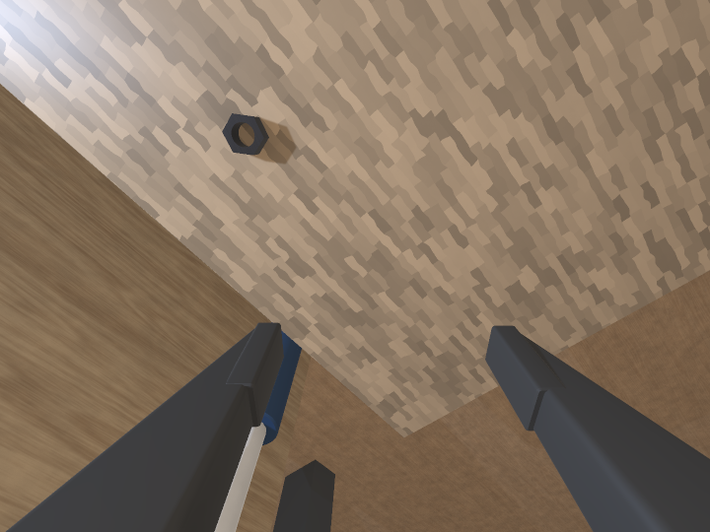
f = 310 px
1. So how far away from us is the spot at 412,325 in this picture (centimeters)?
44 centimetres
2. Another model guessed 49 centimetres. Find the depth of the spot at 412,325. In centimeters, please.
44 centimetres
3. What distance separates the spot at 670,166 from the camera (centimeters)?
35 centimetres
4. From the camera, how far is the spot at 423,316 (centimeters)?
44 centimetres
